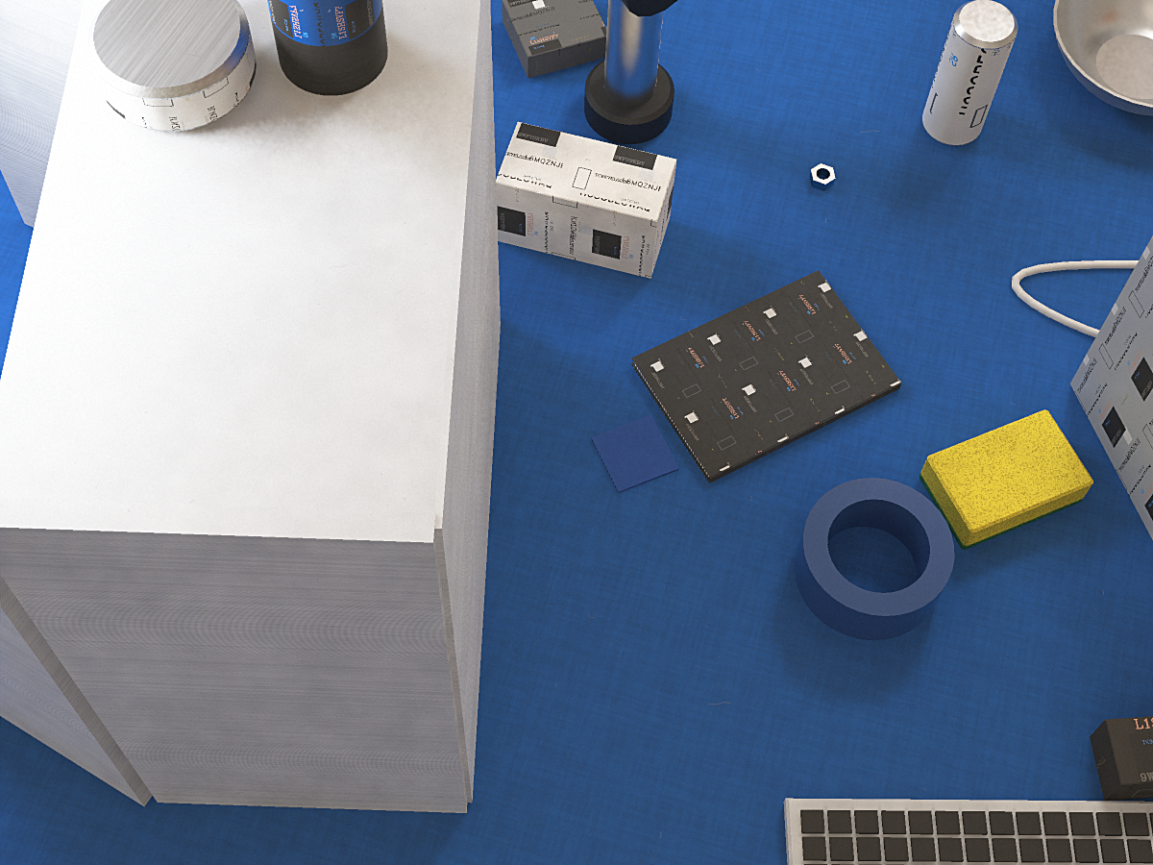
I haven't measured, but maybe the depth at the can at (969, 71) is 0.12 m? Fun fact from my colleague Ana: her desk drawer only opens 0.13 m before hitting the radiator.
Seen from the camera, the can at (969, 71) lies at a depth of 1.4 m.
